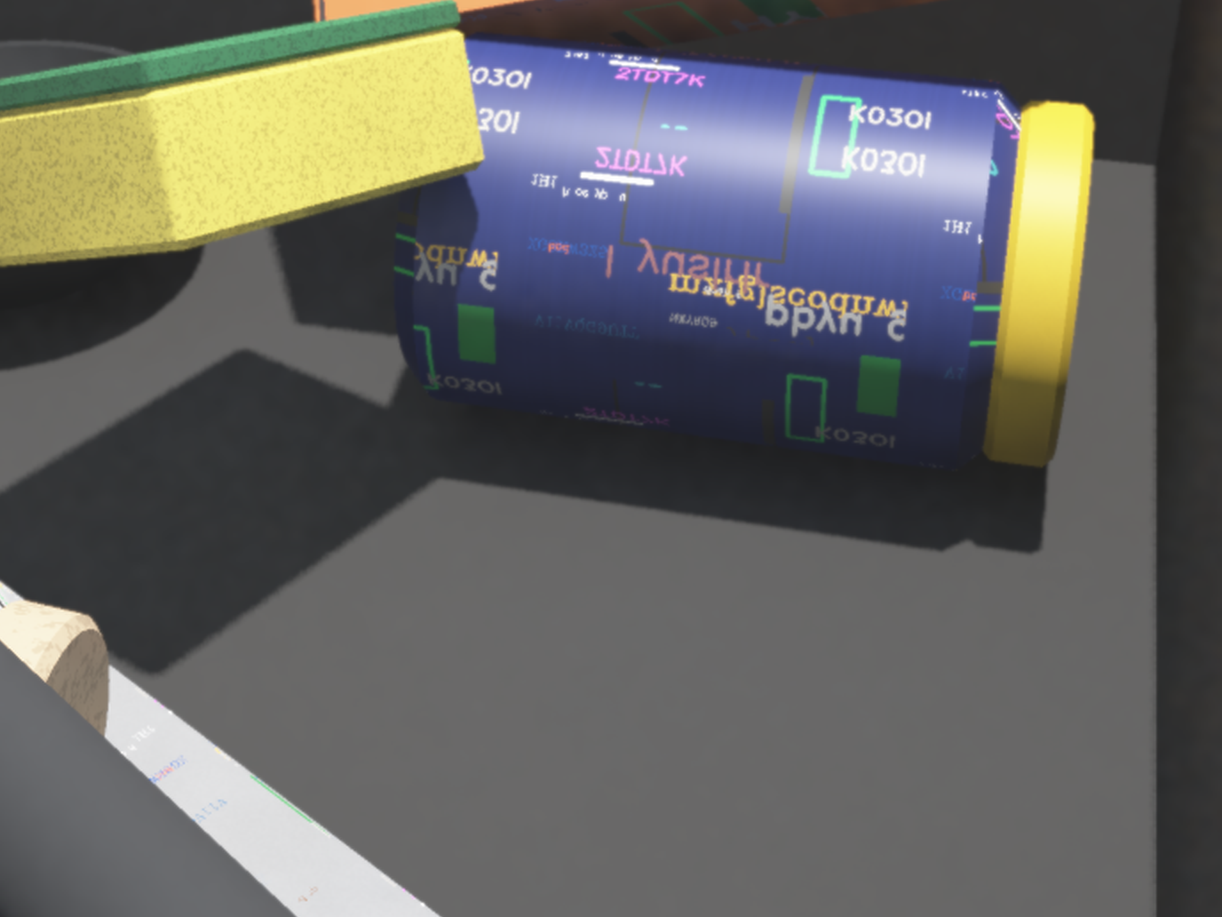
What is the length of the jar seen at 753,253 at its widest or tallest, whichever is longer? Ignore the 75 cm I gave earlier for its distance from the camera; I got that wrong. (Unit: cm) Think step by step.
Distance ≈ 49.8 cm
Edge pixels: (398, 212), (1077, 287)
Size in the image = √((1077 − 398)² + (287 − 212)²) = 683 px
Focal length ≈ 2370 px
Real size = distance × size in the image ÷ focal length = 49.8 × 683 ÷ 2370 = 14.4 cm
